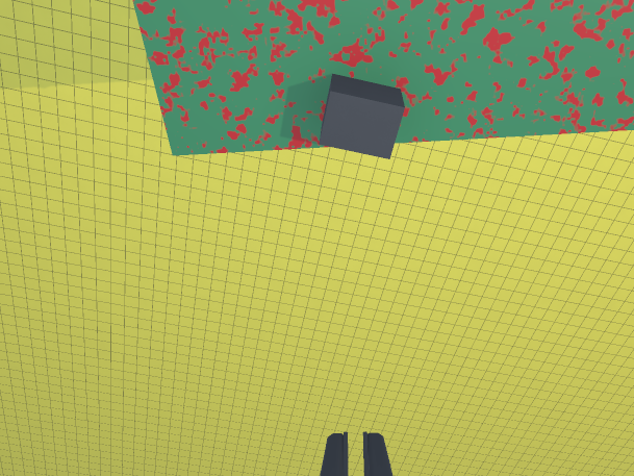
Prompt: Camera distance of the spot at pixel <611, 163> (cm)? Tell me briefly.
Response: About 113 cm from the camera.

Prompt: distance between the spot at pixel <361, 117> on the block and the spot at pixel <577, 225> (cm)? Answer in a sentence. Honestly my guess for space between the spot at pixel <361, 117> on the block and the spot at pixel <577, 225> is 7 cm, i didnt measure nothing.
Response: I'd say 111 cm.

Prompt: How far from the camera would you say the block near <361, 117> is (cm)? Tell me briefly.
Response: Depth: 28 cm.

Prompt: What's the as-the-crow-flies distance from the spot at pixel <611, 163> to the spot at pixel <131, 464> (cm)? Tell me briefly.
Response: Somewhere around 167 cm.

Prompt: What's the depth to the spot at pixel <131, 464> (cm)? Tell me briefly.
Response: Approximately 181 cm.

